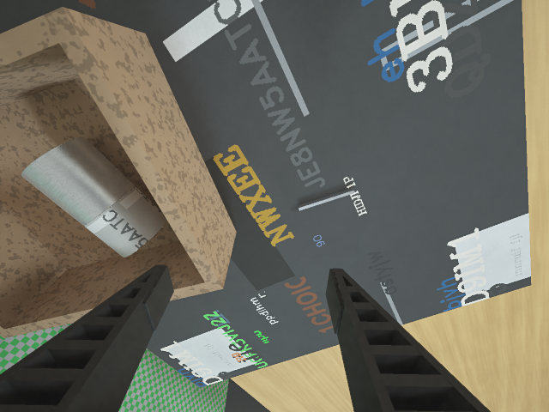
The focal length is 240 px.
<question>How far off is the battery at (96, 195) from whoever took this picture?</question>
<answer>Roughly 120 mm</answer>
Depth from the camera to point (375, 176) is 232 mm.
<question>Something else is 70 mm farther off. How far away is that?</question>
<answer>302 mm</answer>
